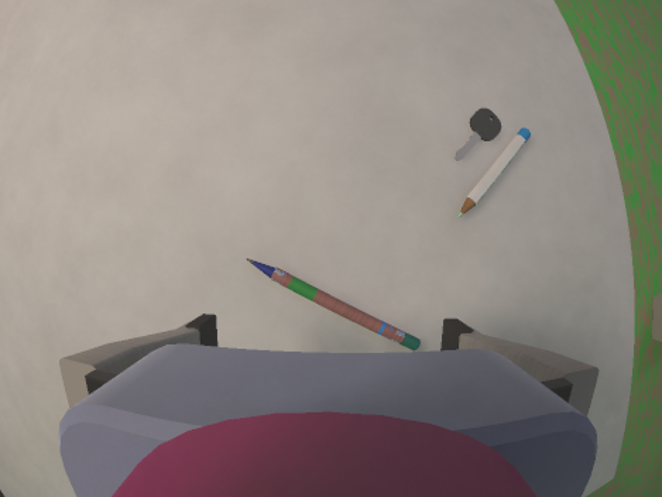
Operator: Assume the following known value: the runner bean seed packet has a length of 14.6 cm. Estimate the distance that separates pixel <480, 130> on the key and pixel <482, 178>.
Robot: 3.8 cm
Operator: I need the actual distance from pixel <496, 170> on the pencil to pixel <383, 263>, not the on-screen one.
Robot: 11 cm
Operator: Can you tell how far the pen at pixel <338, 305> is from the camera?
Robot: 22.9 cm
